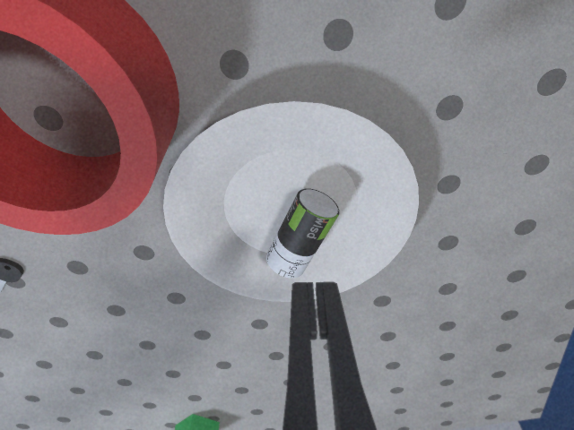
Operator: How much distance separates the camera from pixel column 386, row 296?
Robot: 29 cm
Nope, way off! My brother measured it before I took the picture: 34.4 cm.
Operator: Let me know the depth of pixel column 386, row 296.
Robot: 34.4 cm
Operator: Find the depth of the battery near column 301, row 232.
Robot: 24.5 cm
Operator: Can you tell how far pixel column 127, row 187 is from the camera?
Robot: 19.2 cm
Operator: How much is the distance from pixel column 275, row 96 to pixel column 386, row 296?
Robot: 21.2 cm
